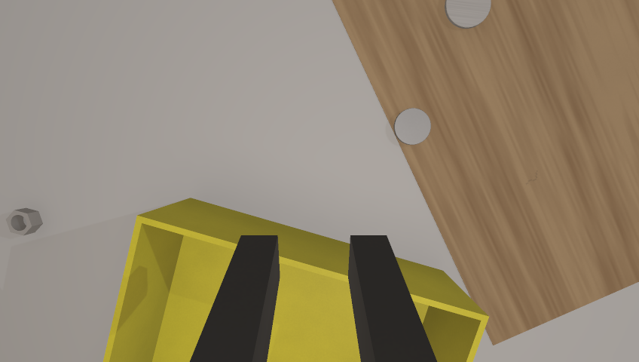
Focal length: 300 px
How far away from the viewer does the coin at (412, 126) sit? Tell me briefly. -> 15.8 cm, roughly.
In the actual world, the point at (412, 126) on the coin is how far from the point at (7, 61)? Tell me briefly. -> Around 22.3 cm.
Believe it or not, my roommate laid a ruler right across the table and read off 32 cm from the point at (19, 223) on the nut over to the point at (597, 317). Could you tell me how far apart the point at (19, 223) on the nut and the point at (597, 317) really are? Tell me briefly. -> It's 32 cm, as stated.
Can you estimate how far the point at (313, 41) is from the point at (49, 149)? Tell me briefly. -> It comes to 15.3 cm.
